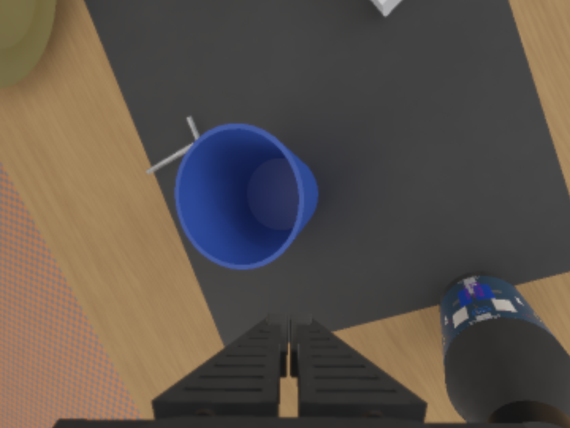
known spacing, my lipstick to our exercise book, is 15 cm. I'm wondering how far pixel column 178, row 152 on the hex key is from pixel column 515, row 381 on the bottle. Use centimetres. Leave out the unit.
29.7
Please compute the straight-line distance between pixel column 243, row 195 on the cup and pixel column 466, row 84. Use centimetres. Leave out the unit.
17.6
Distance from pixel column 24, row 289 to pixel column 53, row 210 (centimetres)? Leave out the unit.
177.8
